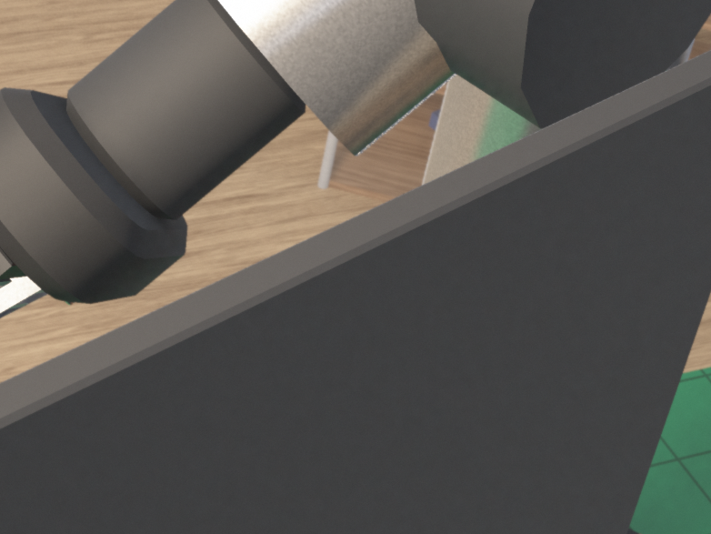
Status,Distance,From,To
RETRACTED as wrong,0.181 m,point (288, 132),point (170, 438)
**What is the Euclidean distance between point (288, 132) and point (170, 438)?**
2.166 m.

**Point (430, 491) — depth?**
0.481 m.

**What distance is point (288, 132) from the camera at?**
2.556 m.

